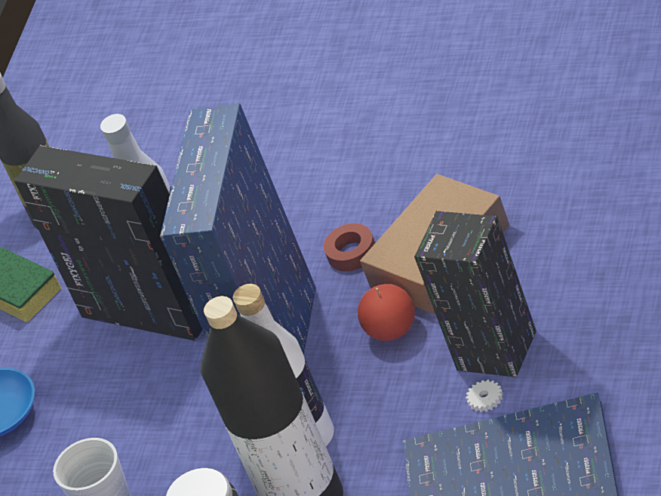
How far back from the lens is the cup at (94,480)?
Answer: ~3.27 m.
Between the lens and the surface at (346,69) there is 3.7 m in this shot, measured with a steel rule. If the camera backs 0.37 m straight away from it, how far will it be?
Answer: 4.07 m.
